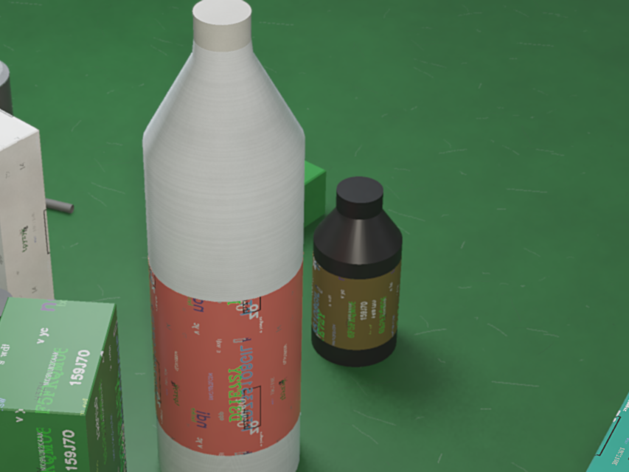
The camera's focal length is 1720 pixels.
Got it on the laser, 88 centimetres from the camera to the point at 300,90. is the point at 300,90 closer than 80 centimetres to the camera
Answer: No
